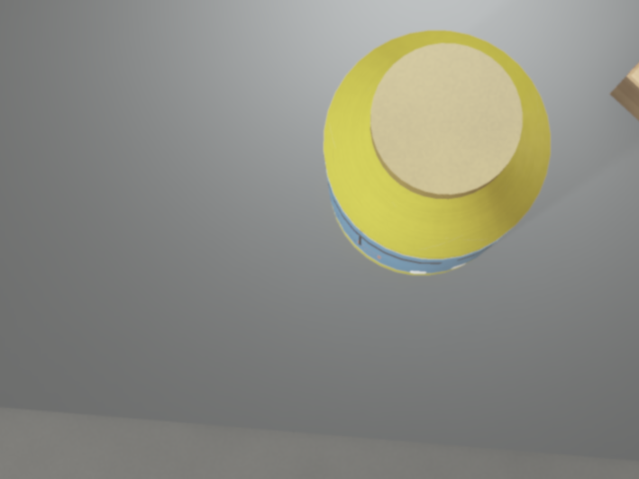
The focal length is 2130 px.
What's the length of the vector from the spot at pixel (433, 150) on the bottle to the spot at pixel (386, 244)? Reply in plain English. That's roughly 5.1 centimeters.
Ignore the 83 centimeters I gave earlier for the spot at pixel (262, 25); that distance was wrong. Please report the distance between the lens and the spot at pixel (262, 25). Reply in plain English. 57.6 centimeters.
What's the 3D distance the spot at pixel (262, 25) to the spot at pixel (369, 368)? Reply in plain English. roughly 9.7 centimeters
